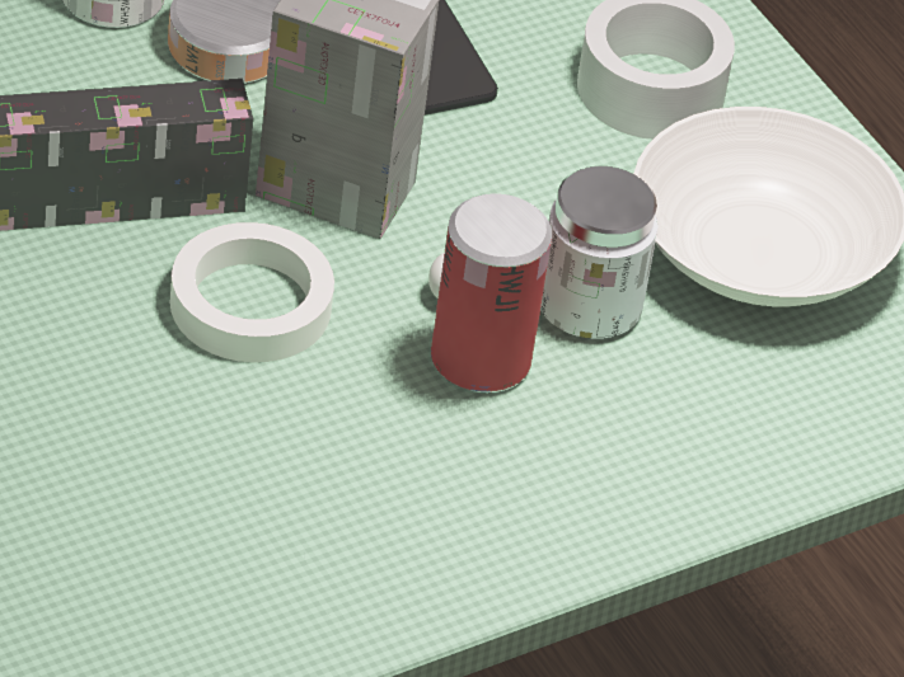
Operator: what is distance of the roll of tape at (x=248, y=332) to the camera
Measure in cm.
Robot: 269 cm
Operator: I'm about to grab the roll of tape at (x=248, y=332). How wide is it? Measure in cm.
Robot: 10 cm
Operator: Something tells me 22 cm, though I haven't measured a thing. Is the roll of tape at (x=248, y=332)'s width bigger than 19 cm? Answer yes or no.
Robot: no
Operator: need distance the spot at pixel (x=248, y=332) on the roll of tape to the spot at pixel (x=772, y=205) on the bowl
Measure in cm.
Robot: 40 cm
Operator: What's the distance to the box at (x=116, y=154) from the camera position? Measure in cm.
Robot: 275 cm
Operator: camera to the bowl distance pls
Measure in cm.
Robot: 286 cm
